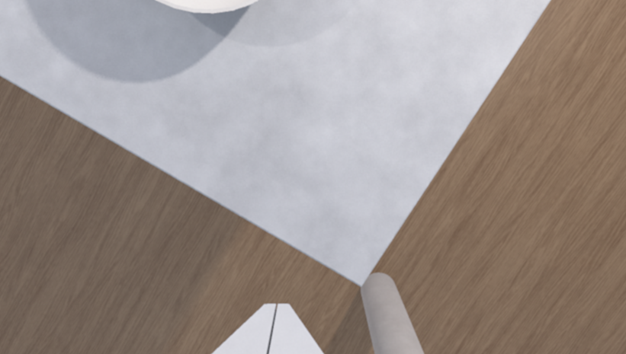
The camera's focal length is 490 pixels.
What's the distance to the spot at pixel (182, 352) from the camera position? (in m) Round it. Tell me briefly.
About 1.28 m.
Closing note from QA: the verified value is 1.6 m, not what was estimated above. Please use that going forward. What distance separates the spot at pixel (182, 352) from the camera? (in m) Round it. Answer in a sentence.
The depth is 1.6 m.
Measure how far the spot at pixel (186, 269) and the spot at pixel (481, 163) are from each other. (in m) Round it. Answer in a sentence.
It comes to 0.98 m.
